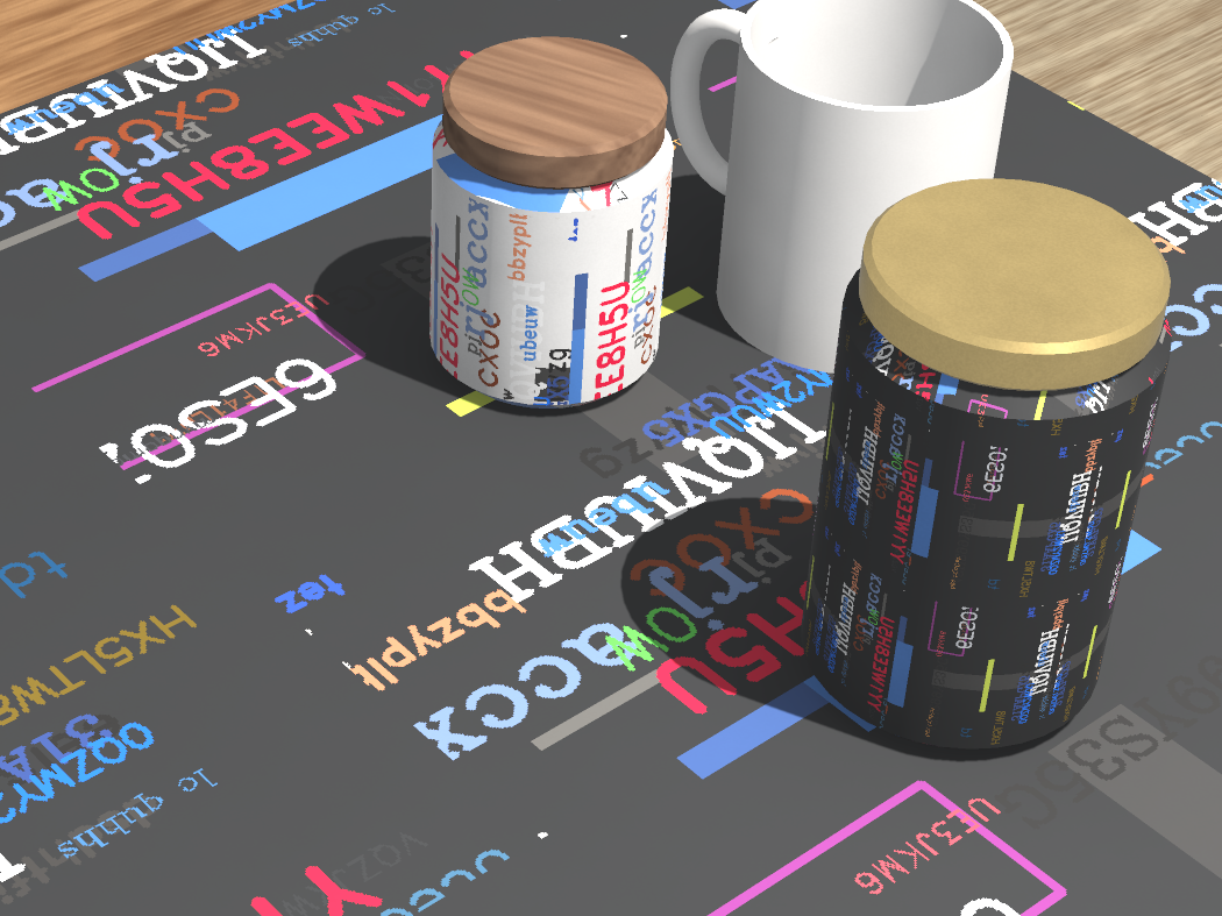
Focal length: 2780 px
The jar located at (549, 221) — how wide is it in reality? Just about 7.4 centimetres.
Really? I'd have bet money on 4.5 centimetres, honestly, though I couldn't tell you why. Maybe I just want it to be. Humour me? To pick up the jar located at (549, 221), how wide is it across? It measures about 7.4 centimetres.
